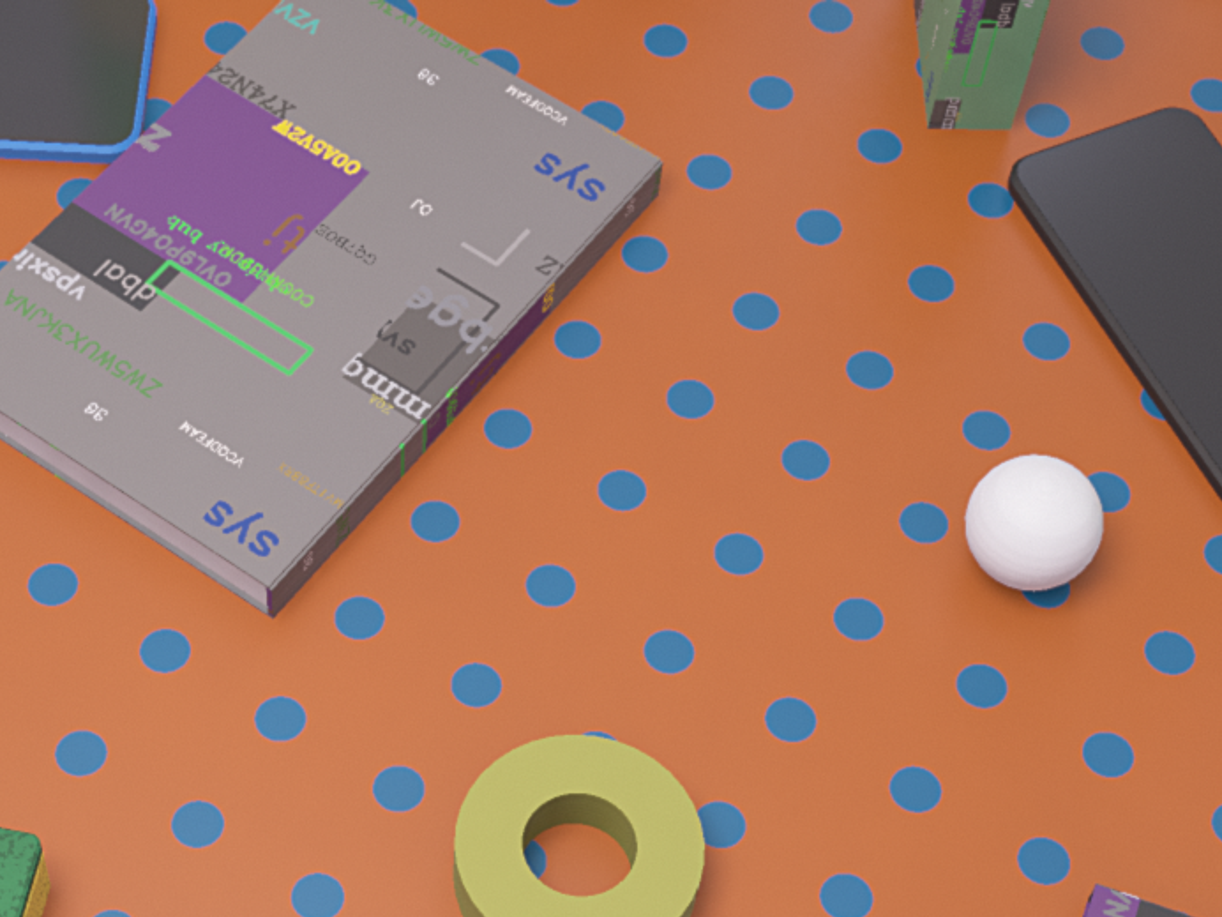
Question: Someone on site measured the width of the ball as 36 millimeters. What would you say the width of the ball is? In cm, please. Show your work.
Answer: Real size ≈ 3.6 cm (from the question)
So the width is 3.6 cm.
